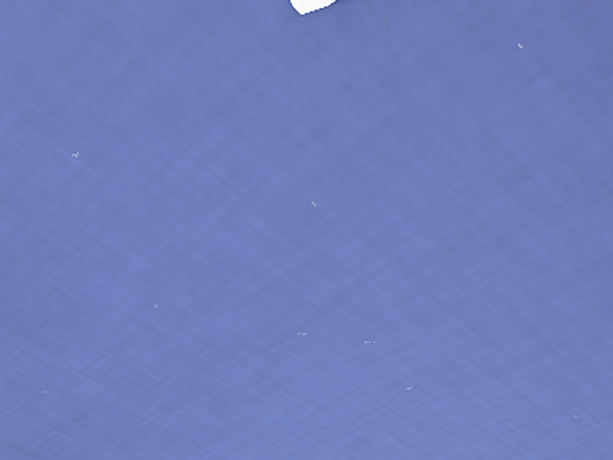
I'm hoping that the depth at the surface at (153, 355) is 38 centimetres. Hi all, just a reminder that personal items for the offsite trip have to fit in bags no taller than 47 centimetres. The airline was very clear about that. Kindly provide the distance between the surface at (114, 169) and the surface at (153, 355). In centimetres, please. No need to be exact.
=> Roughly 10 centimetres
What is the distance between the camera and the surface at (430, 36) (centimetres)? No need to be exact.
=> Roughly 18 centimetres
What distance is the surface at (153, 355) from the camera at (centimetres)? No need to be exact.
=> Roughly 29 centimetres
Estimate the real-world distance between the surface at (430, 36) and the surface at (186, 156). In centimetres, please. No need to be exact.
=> Roughly 9 centimetres
